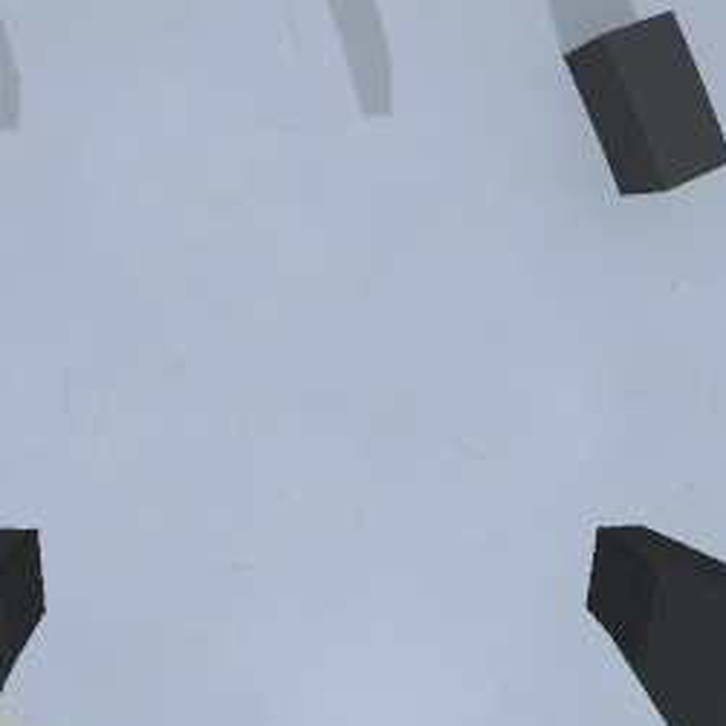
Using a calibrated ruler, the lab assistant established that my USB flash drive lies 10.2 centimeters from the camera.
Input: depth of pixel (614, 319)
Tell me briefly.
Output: Its depth is about 23.4 centimeters.
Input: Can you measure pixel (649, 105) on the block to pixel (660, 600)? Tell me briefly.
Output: It comes to 14.2 centimeters.
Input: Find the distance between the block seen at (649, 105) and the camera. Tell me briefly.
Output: The depth is 19.6 centimeters.
